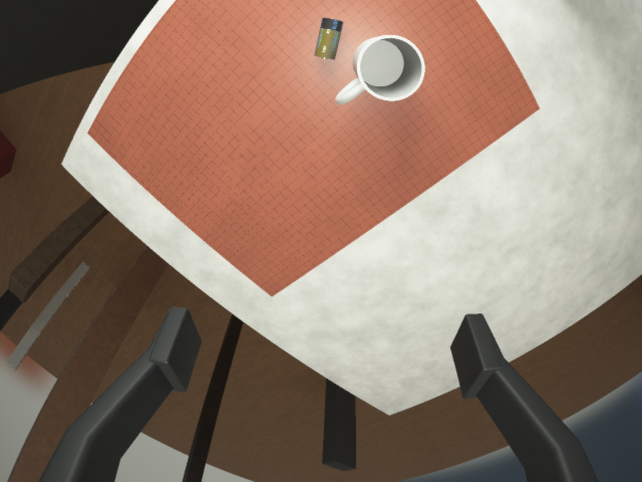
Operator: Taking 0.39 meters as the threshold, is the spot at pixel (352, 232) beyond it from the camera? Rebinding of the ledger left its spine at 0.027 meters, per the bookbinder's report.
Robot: Yes.
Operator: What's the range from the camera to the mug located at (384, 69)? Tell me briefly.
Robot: About 0.37 meters.
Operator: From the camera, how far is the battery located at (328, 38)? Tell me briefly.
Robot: Somewhere near 0.334 meters.
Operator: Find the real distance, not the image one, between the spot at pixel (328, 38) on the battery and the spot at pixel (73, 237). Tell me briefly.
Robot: Around 1.349 meters, point to point.
